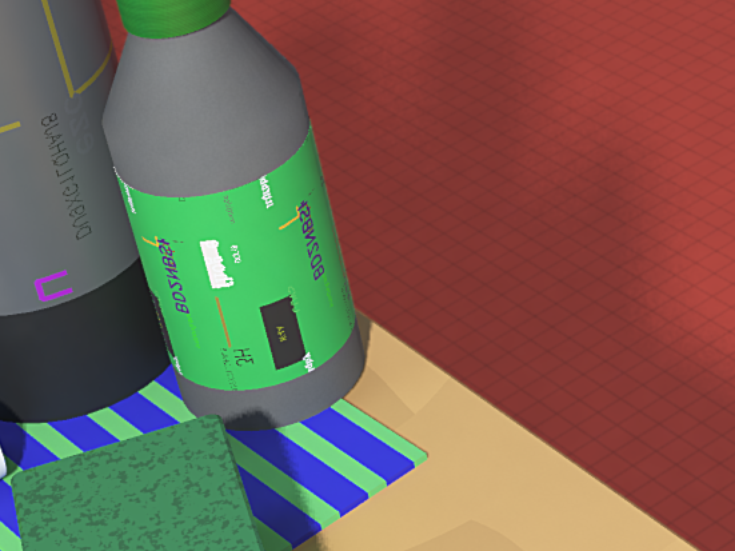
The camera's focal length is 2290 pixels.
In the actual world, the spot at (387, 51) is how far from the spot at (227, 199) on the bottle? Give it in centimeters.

211.4 centimetres.

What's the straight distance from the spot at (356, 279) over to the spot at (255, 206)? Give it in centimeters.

171.7 centimetres.

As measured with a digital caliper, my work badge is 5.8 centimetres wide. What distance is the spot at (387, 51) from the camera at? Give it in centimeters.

270.9 centimetres.

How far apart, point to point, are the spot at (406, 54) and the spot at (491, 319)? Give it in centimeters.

56 centimetres.

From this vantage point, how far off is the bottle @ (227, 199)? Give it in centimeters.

61 centimetres.

